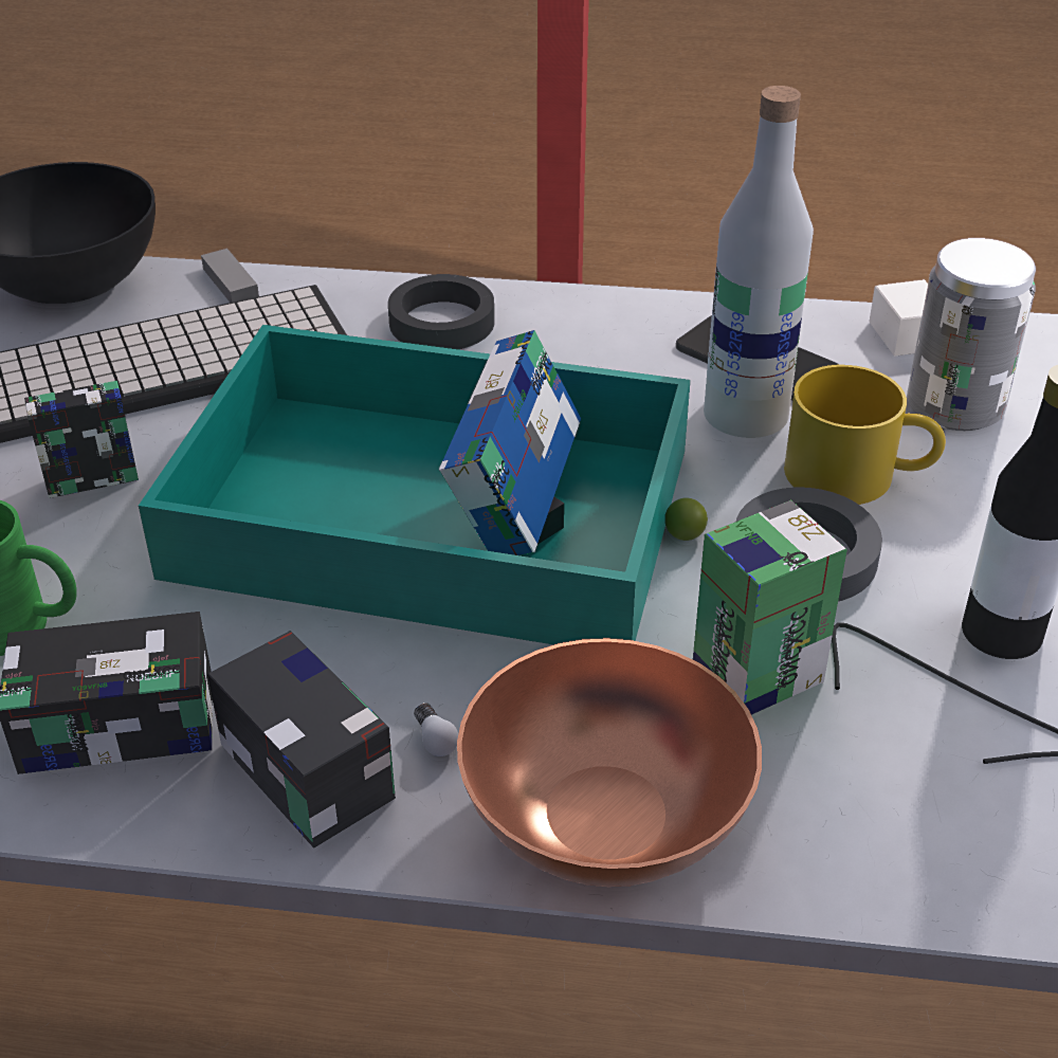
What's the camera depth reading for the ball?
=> ~120 cm
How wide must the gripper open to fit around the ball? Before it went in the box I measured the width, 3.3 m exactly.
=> About 3.3 cm, going by the photo. Is 3.3 m a typo?
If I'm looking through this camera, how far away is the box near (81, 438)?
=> ~124.1 cm
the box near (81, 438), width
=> ~7.4 cm
